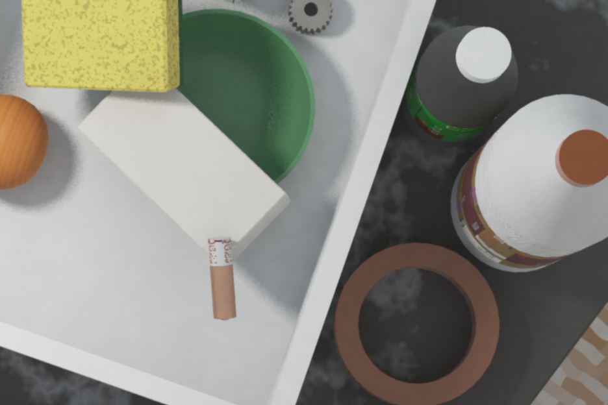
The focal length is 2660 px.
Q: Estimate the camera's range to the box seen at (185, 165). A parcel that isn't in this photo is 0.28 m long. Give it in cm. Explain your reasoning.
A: Real size ≈ 12.9 cm
Edge pixels: (110, 92), (258, 235)
Size in pixels = √((258 - 110)² + (235 - 92)²) = 206 px
Depth = focal length · real size / size in pixels = 2660 · 12.9 / 206 = 166.6 cm
